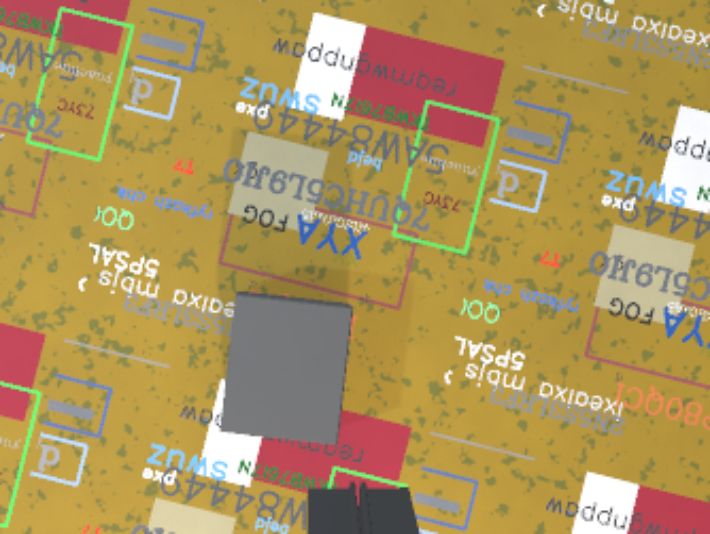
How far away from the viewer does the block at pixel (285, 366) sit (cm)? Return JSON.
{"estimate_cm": 36.6}
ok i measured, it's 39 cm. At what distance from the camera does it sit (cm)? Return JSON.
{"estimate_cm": 39}
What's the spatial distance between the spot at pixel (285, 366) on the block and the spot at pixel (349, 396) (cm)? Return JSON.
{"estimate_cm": 5.8}
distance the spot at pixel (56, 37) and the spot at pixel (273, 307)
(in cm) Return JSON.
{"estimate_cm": 19.8}
